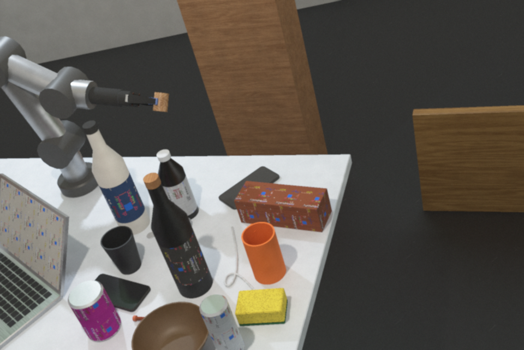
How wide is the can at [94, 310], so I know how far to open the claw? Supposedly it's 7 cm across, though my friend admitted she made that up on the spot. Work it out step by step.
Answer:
Depth ≈ 138.7 cm
Edge pixels: (78, 320), (111, 301)
Apparent size = √((111 − 78)² + (320 − 301)²) = 38 px
Focal length ≈ 690 px
Physical size = depth × apparent size ÷ focal length = 138.7 × 38 ÷ 690 = 7.6 cm
